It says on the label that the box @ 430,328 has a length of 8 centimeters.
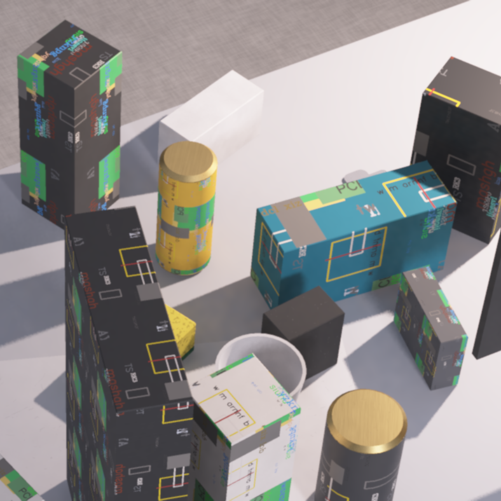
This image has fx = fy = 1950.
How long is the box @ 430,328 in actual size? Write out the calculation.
Physical size = 8.0 cm, as given
There's nothing to calculate: the length is 8.0 cm.
